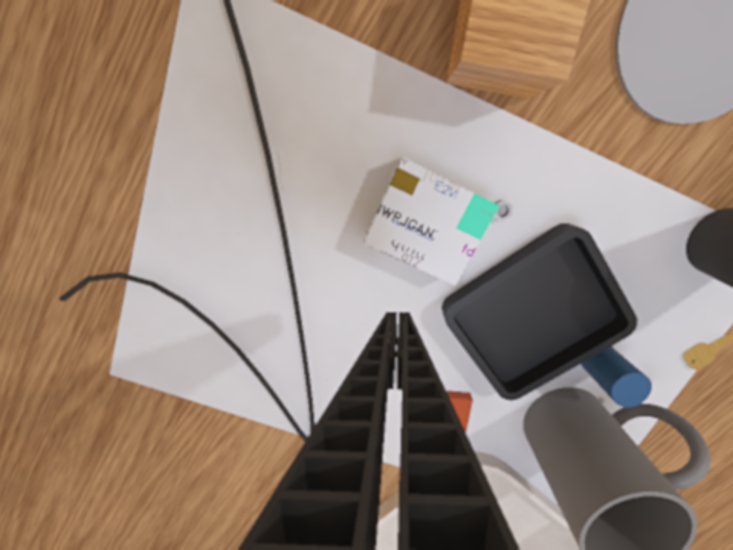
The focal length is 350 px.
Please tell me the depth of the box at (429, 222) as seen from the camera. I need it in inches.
Measured from the camera, the box at (429, 222) is 8.8in away.
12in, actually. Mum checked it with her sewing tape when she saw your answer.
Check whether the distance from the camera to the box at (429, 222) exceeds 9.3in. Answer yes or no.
Yes.
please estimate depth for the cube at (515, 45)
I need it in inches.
The cube at (515, 45) sits 8.9in from the camera.
